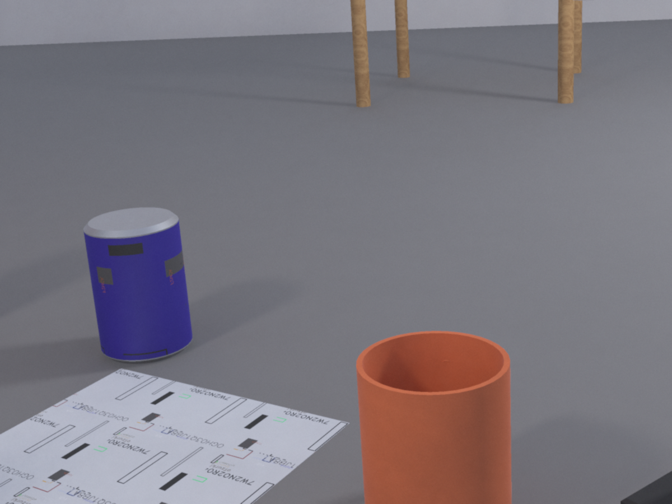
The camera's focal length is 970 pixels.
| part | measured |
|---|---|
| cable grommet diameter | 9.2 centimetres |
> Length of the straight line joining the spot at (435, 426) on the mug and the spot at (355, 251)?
55.3 centimetres.
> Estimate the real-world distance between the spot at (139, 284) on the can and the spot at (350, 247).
32.6 centimetres.
